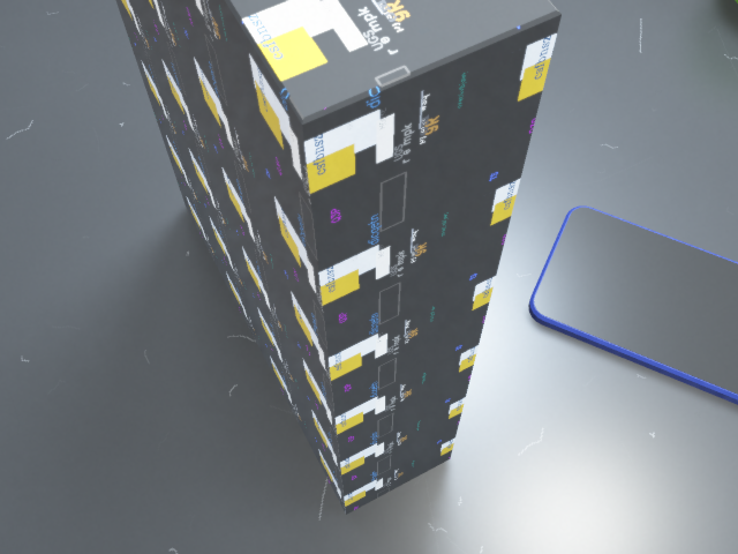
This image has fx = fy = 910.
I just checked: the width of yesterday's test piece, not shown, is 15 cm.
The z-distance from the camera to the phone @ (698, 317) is 46.6 cm.
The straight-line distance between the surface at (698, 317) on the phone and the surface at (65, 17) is 42.3 cm.
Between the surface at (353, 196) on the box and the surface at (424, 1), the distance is 4.3 cm.
